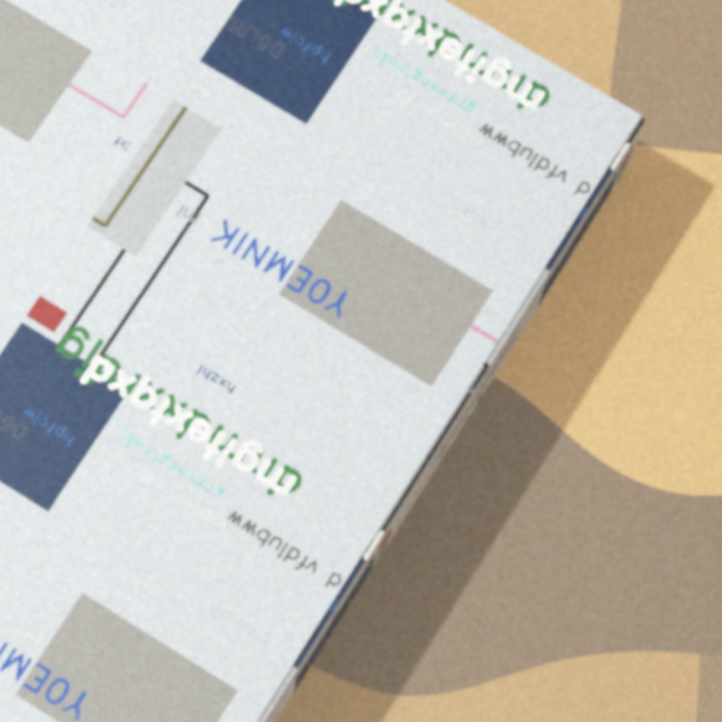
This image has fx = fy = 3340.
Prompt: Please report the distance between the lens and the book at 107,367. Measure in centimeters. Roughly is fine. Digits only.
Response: 58

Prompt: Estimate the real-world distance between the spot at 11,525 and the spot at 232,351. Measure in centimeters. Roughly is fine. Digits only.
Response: 5

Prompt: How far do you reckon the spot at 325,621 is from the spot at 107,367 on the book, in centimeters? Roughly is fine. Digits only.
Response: 6

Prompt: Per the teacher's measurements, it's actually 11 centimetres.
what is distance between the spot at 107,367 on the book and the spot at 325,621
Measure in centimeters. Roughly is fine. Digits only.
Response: 11

